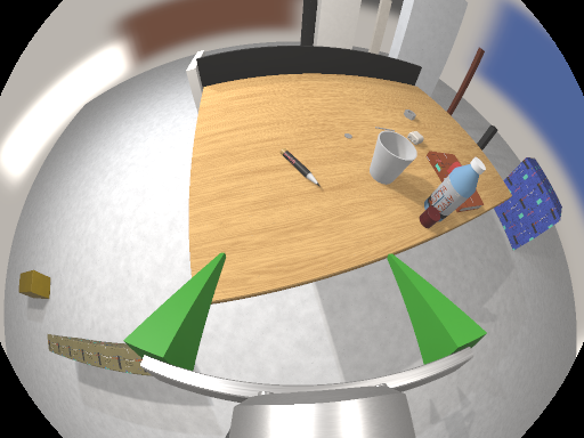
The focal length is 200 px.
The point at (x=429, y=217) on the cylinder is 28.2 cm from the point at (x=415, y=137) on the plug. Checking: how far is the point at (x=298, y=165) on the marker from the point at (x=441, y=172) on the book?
Approximately 38.1 cm
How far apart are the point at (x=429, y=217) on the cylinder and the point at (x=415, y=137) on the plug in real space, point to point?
28.2 cm
